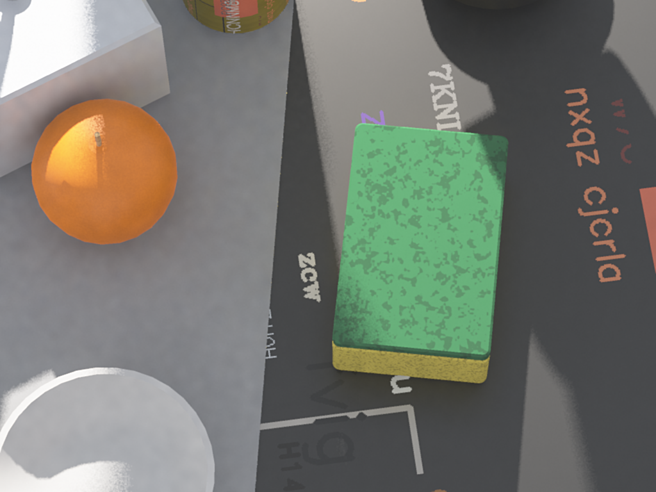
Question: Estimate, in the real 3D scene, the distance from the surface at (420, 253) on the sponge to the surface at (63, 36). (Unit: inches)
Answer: Roughly 7.2 inches

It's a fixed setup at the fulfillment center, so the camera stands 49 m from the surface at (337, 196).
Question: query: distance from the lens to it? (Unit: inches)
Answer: I think there's been a mix-up: it looks like 48.8 inches, not 49 m.

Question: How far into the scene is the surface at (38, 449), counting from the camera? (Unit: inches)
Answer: Roughly 46.7 inches

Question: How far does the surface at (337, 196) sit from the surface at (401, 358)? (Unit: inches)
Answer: Roughly 3.7 inches

